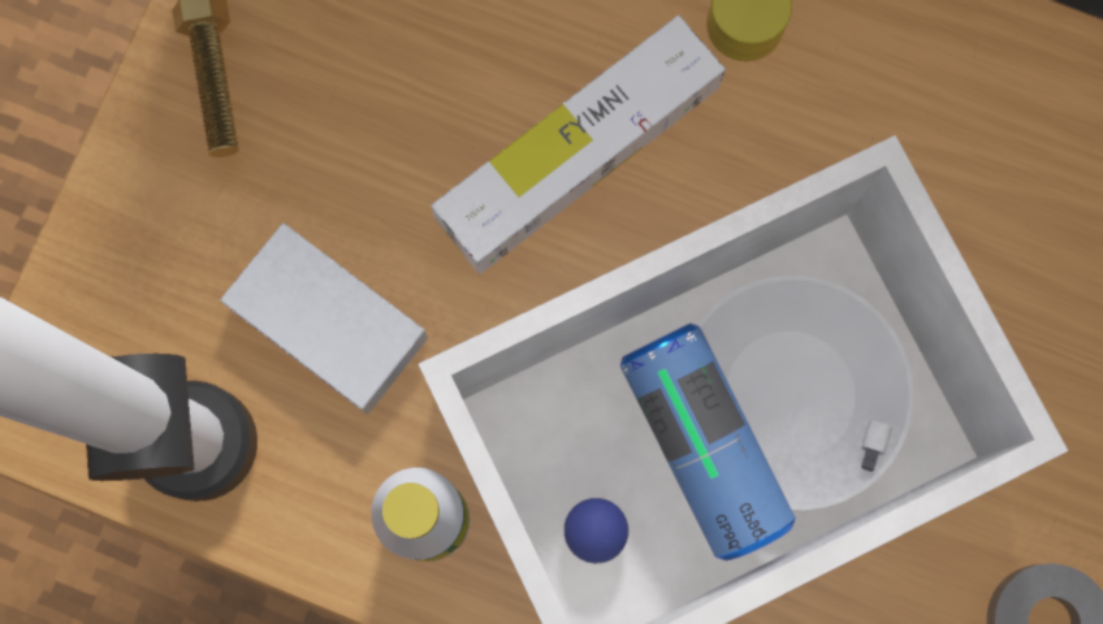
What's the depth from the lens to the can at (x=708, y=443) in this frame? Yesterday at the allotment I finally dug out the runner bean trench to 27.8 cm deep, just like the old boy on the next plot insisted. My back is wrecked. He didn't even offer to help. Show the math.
Real span ≈ 13.3 cm
Edge pixels: (656, 339), (760, 547)
Span in the image = sqrt((760 - 656)^2 + (547 - 339)^2) = 233 px
Focal length ≈ 1540 px
Distance = focal length * real span / span in the image = 1540 * 13.3 / 233 = 87.9 cm
